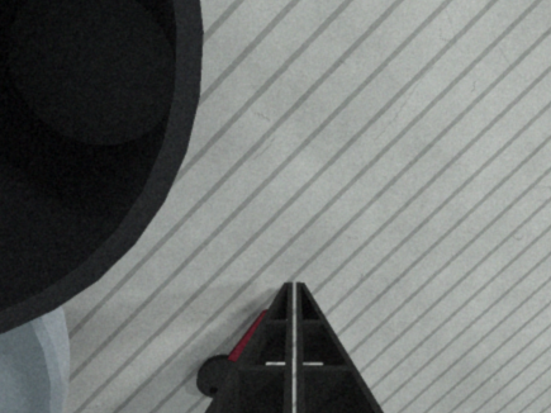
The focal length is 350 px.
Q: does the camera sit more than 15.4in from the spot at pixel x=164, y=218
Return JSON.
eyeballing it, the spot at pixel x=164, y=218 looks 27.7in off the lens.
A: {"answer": false}
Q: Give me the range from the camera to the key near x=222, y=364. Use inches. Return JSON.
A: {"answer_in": 6.4}
